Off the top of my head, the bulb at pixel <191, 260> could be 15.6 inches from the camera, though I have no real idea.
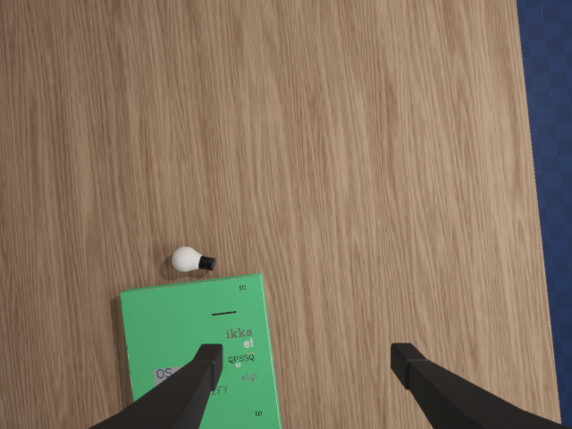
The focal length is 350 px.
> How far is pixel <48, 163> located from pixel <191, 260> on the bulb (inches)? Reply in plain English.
The 3D distance between pixel <191, 260> on the bulb and pixel <48, 163> comes to 7.4 inches.
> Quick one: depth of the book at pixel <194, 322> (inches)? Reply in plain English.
The book at pixel <194, 322> is at a depth of 13.8 inches.
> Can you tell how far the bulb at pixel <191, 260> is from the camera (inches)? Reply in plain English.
Measured from the camera, the bulb at pixel <191, 260> is 13.7 inches away.
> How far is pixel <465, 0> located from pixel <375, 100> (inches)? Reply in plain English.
The vector from pixel <465, 0> to pixel <375, 100> has a length of 5.3 inches.
